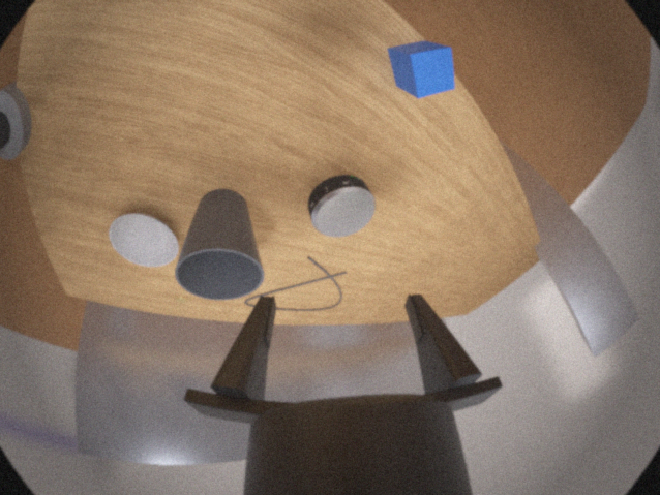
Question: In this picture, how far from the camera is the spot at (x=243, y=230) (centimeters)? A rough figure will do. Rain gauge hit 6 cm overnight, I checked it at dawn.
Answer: 22 cm

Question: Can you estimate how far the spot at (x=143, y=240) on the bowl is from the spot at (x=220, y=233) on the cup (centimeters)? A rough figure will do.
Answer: 18 cm

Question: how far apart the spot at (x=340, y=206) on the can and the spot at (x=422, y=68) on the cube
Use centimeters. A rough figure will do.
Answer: 18 cm

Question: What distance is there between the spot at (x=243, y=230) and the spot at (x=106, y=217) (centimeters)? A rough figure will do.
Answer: 22 cm

